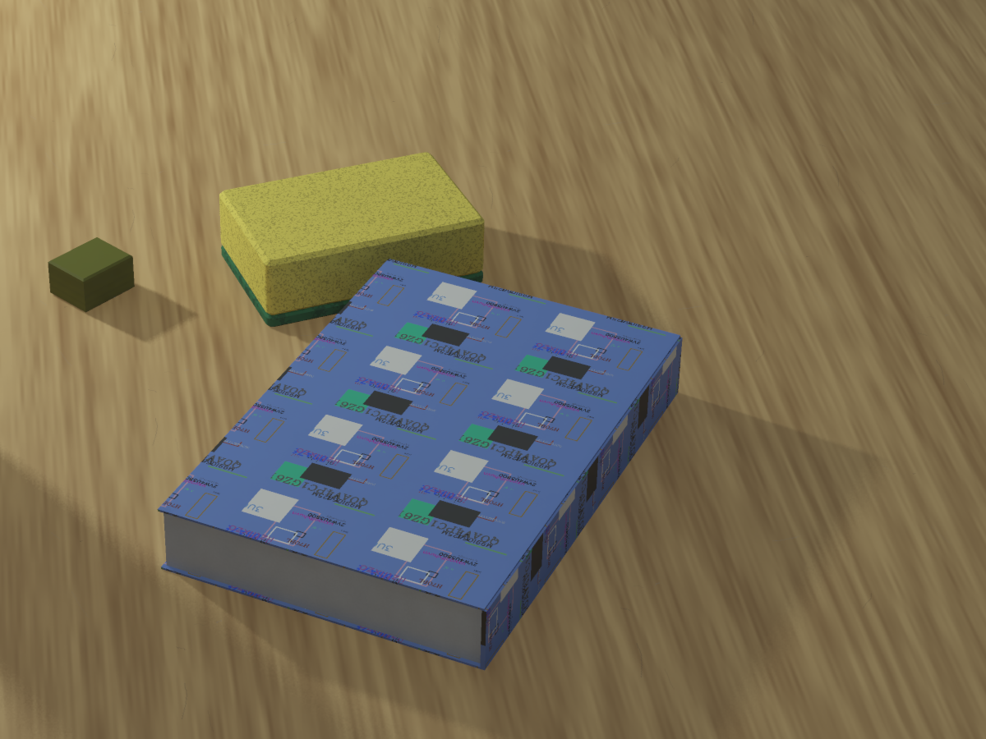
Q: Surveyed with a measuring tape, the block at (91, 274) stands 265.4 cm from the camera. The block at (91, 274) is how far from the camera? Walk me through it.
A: Depth ≈ 265.4 cm, as given
So the depth is 265.4 cm.
